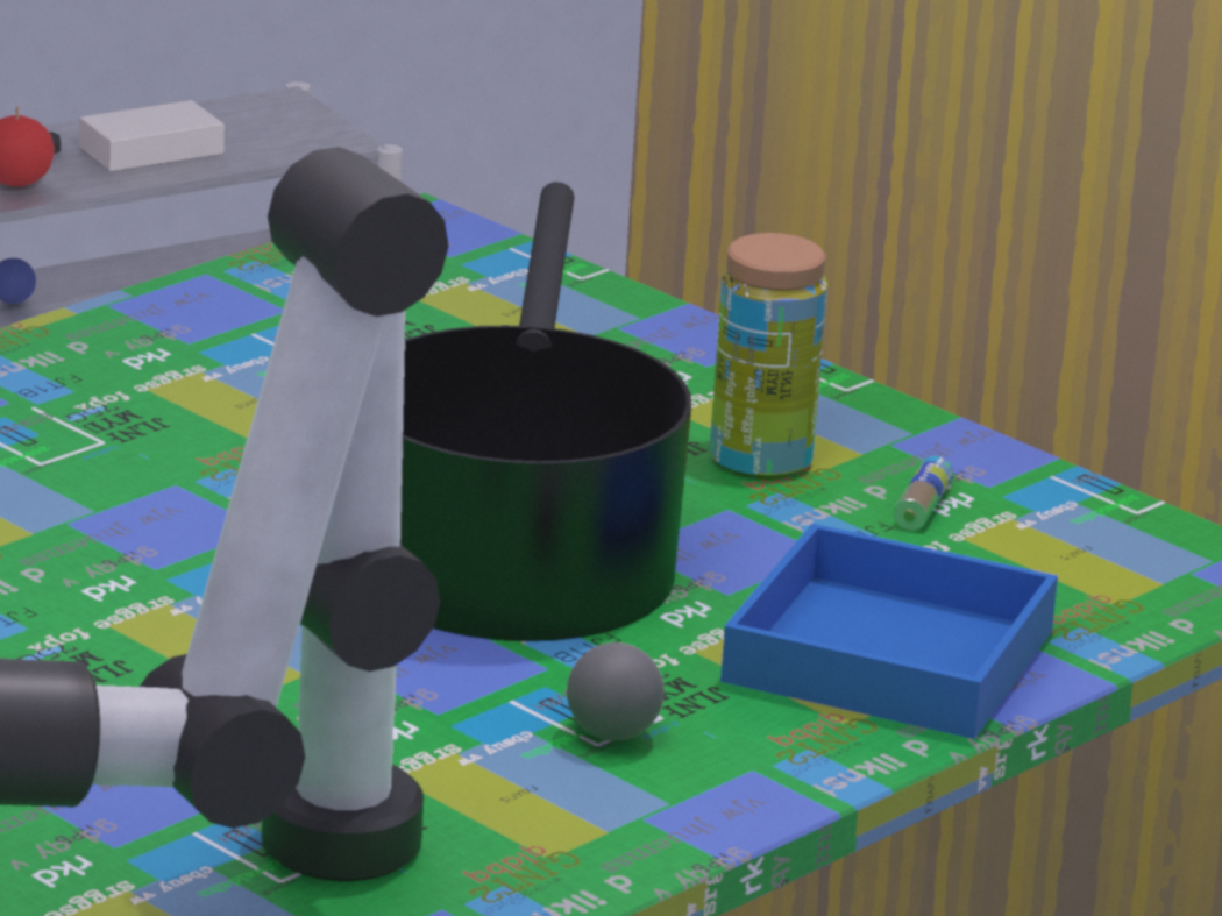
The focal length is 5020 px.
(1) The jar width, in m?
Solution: Close to 0.06m.
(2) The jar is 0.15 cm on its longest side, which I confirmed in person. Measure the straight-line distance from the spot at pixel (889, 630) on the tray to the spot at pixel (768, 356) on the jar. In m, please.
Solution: 0.23m
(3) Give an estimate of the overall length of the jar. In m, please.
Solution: It looks closer to 0.15m, so I'd double-check that 0.15 cm.
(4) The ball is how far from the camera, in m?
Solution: That's 2.76m.
